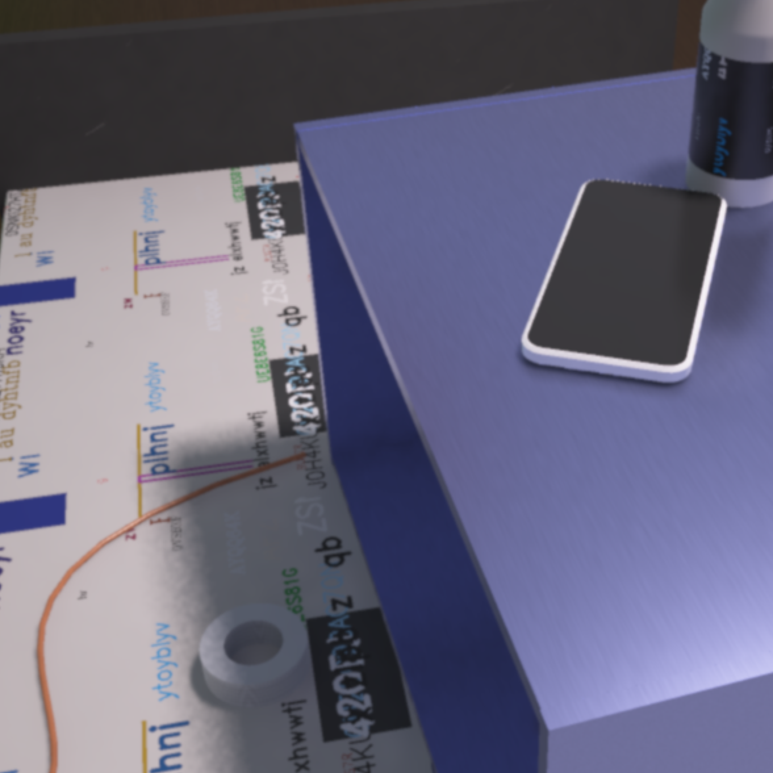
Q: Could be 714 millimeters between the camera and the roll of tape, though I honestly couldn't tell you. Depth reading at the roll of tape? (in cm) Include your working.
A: Actual span ≈ 5.5 cm
Edges: (203, 665), (306, 644)
Span in the image = sqrt((306 - 203)^2 + (665 - 644)^2) = 105 px
Focal length ≈ 1330 px
Distance = focal length * actual span / span in the image = 1330 * 5.5 / 105 = 69.7 cm
